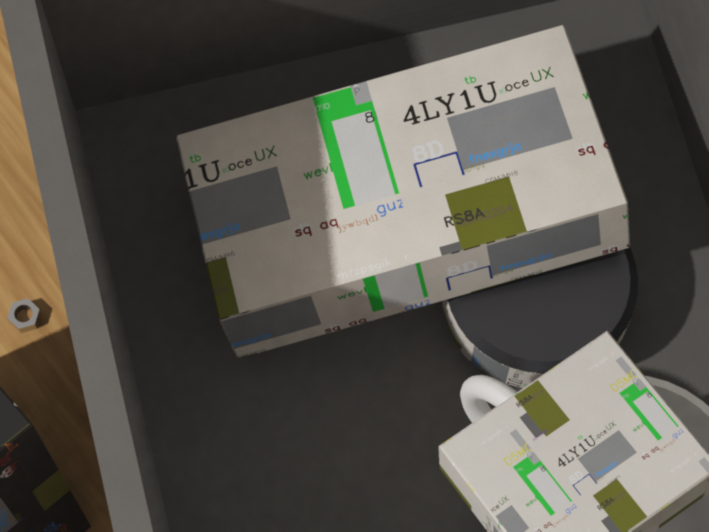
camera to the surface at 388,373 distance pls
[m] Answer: 0.909
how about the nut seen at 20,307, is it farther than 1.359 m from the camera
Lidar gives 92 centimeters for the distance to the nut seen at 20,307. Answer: No.
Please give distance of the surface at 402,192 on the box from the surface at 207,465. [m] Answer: 0.151
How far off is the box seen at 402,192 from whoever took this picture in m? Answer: 0.865
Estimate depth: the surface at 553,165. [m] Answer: 0.86
